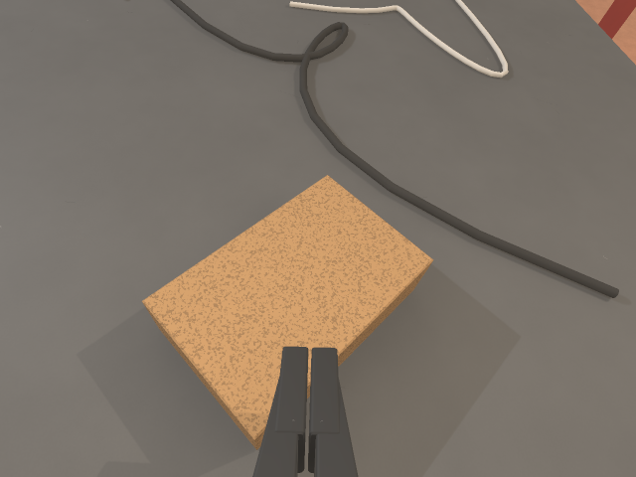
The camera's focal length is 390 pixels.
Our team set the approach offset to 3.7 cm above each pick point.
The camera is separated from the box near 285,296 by 16.7 cm.
